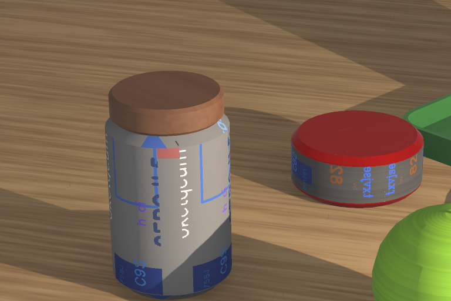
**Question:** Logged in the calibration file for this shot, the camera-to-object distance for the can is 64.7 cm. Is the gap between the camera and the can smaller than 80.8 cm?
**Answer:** yes

